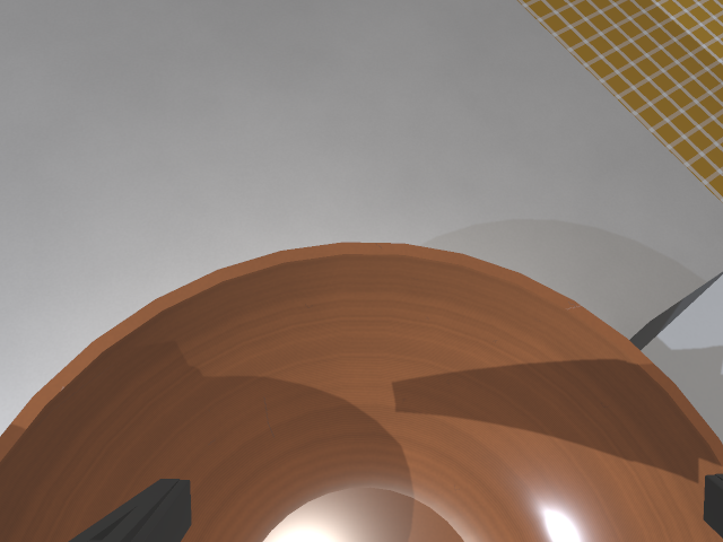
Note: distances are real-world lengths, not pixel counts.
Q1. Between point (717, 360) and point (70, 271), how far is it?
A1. about 176 mm

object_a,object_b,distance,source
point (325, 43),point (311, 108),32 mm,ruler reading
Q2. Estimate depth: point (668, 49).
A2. about 1271 mm

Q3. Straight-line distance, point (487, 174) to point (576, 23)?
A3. about 1241 mm

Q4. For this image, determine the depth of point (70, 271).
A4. about 181 mm

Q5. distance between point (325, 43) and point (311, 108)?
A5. 32 mm

